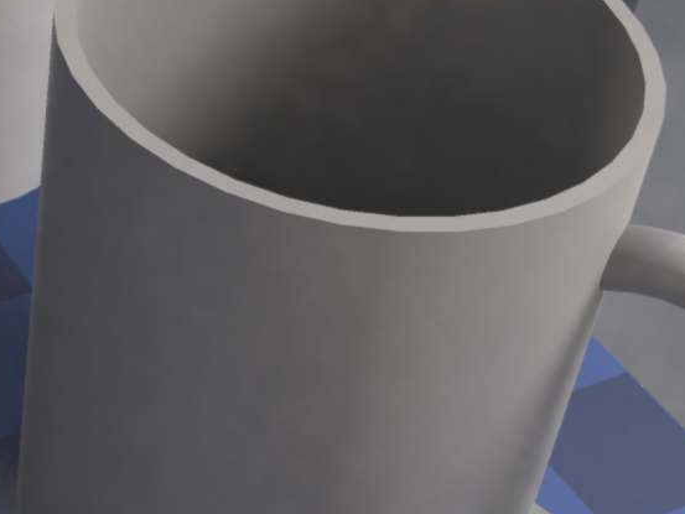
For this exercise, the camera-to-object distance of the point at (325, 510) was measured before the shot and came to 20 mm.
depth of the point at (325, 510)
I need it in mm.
About 287 mm, going by the photo. Is 20 mm a typo?

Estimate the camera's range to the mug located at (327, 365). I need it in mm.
About 269 mm.

